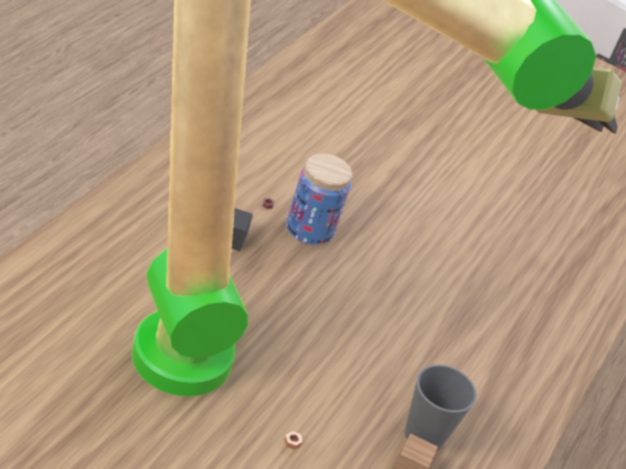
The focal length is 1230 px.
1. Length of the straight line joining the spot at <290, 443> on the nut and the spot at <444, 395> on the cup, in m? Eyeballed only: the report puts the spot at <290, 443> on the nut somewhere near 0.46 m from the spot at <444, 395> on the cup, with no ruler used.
0.22
